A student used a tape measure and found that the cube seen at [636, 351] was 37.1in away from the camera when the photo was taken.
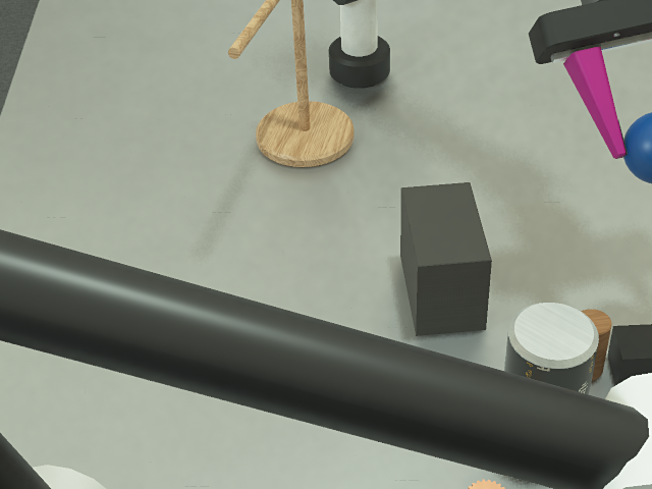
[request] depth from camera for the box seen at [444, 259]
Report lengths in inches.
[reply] 37.9
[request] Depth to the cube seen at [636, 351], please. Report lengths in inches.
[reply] 37.1
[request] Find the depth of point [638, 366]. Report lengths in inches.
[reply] 37.1
